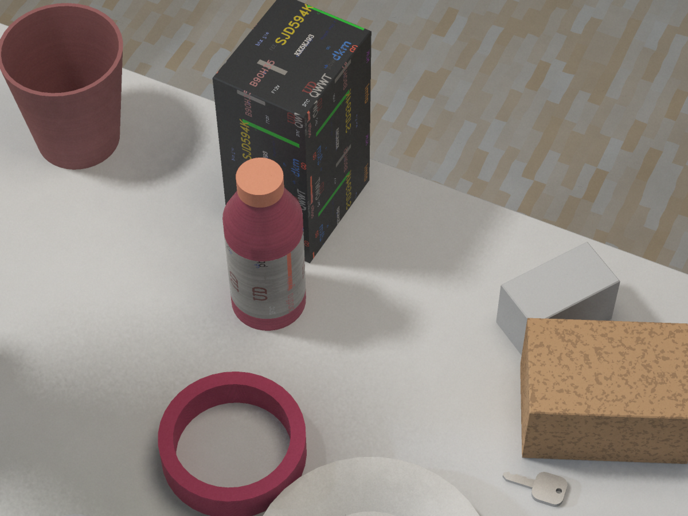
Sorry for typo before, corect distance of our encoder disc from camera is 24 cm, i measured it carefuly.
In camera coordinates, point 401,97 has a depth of 251.7 cm.
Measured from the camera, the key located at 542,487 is 107 cm away.
